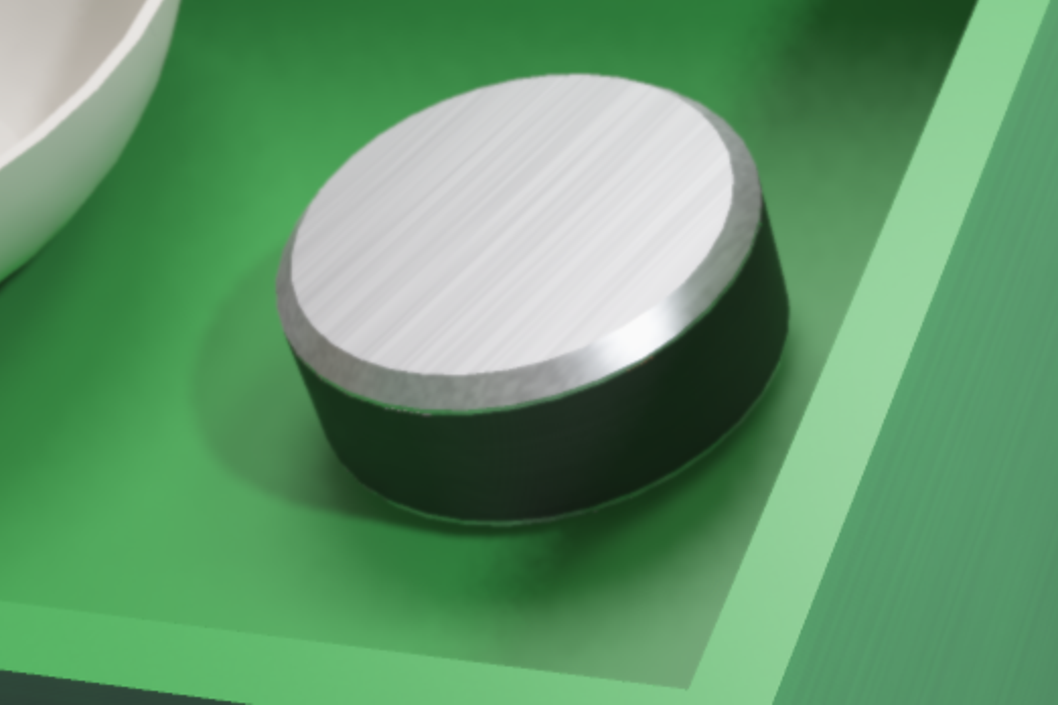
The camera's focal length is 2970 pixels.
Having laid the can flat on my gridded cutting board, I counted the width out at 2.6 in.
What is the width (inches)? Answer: 2.6 in
